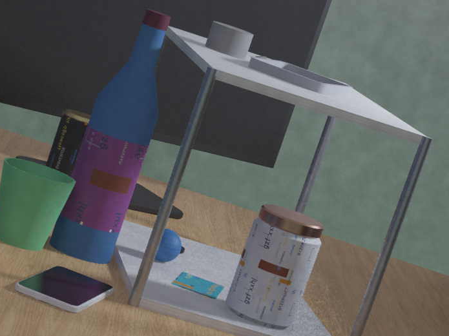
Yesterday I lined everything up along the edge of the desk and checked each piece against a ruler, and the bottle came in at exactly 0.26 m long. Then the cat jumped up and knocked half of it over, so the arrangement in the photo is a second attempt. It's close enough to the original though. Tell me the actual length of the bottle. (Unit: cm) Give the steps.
Real size ≈ 26.0 cm (your figure)
So the length is 26.0 cm.
